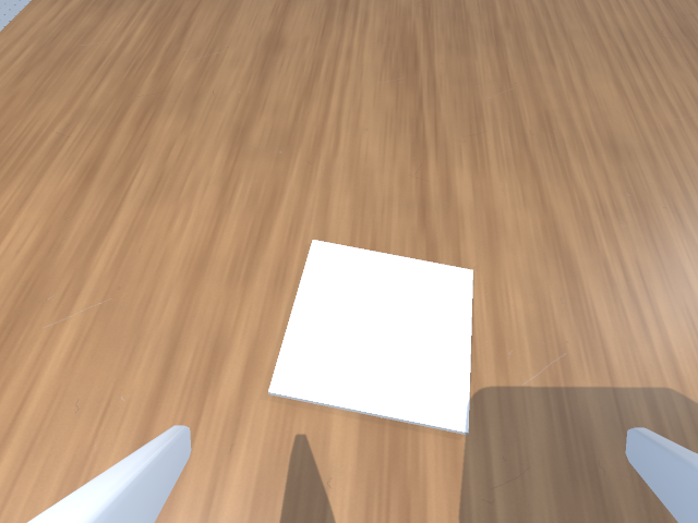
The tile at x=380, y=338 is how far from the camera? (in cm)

22.3 centimetres

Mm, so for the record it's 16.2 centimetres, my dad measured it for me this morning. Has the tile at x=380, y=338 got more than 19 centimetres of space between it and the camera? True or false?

False

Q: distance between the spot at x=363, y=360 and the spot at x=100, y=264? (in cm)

9.9 centimetres

